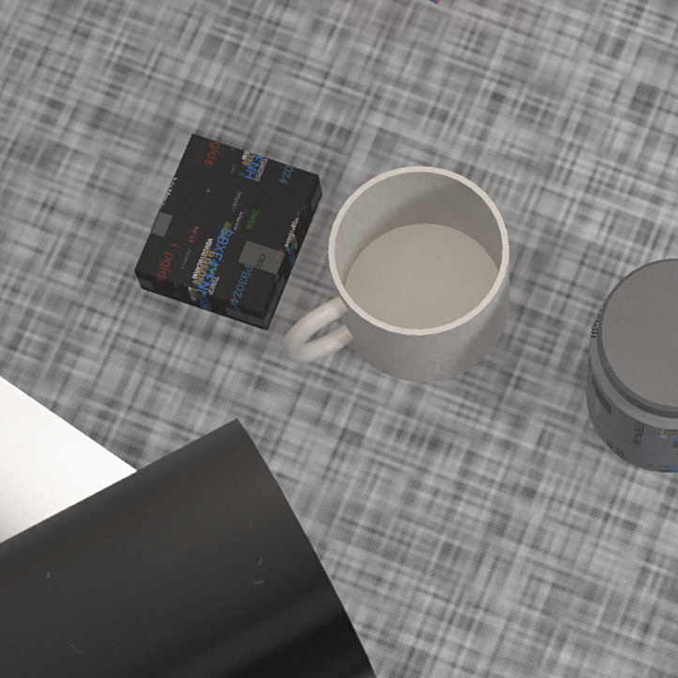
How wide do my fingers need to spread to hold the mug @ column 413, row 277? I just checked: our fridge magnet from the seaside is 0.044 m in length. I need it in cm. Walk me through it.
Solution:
Depth ≈ 131.2 cm
Opposite edges: (329, 259), (508, 288)
Apparent size = √((508 - 329)² + (288 - 259)²) = 181 px
Focal length ≈ 2620 px
Actual size = depth × apparent size / focal length = 131.2 × 181 / 2620 = 9.1 cm
